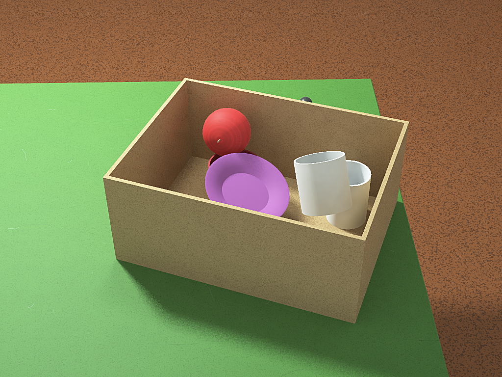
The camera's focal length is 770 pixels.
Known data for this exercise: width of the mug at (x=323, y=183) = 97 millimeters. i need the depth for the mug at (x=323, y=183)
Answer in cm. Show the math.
True size = 9.7 cm (your figure)
Opposite edges: (298, 187), (348, 179)
Apparent size = √((348 - 298)² + (187 - 179)²) = 51 px
Distance from the camera = focal length × true size / apparent size = 770 × 9.7 / 51 = 146.5 cm
